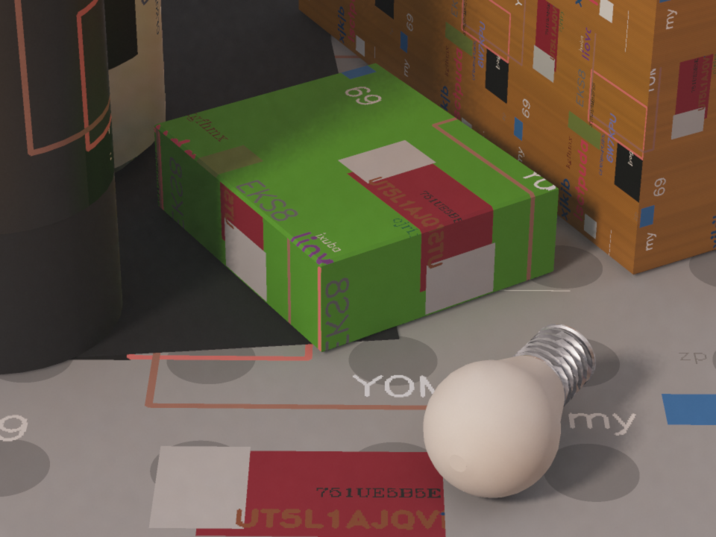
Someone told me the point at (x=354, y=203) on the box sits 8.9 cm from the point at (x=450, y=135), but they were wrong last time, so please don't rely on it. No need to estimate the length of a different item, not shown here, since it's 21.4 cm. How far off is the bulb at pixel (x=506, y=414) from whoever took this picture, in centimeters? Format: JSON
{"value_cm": 46}
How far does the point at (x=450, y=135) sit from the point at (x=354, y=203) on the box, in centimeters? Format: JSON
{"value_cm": 4.5}
